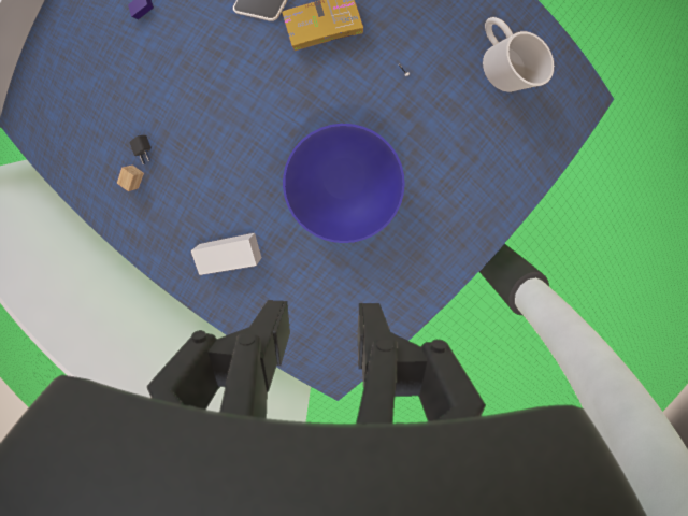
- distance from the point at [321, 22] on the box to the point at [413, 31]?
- 131 millimeters
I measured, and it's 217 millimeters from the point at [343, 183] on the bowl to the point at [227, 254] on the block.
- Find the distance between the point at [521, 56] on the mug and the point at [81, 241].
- 1062 millimeters
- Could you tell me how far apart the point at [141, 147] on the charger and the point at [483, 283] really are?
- 1357 millimeters
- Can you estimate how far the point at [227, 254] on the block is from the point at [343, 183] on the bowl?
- 217 millimeters
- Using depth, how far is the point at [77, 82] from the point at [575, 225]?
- 1857 millimeters
